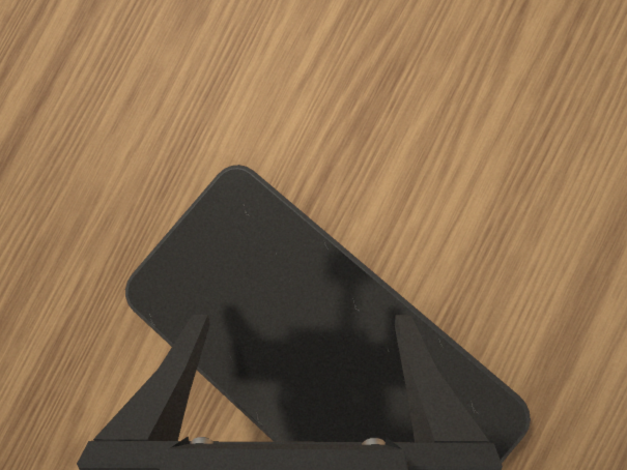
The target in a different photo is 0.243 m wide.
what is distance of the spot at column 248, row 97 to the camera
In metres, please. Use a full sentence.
The spot at column 248, row 97 is at a depth of 0.169 m.
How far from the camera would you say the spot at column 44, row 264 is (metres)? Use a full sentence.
Relative to the camera, the spot at column 44, row 264 sits at a depth of 0.172 m.
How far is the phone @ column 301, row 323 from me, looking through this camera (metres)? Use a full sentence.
Measured from the camera, the phone @ column 301, row 323 is 0.153 m away.
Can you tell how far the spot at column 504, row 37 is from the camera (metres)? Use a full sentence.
Relative to the camera, the spot at column 504, row 37 sits at a depth of 0.162 m.
